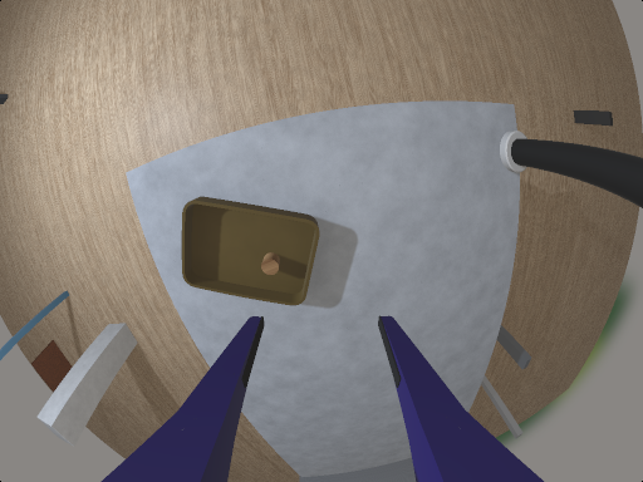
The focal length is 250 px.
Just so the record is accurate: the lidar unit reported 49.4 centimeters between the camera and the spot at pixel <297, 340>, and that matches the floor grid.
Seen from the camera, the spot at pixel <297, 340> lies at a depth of 49.4 centimeters.
